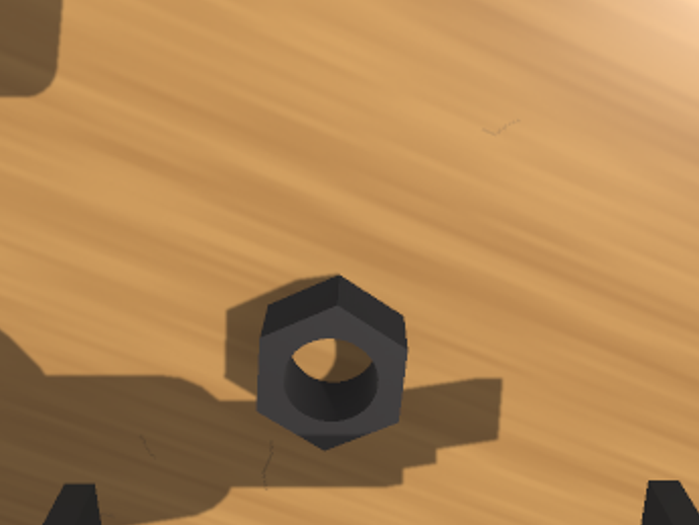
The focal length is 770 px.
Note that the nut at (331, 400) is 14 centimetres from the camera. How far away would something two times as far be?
28 centimetres

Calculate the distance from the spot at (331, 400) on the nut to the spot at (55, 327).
5.2 centimetres

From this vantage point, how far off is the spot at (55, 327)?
14.2 centimetres

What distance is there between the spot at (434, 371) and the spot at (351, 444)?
2.3 centimetres

